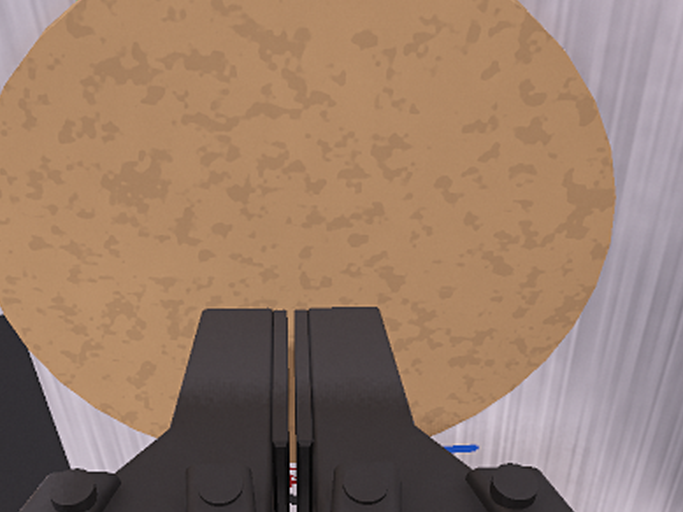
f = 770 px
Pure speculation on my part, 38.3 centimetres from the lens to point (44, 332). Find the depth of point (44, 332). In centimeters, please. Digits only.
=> 12.8
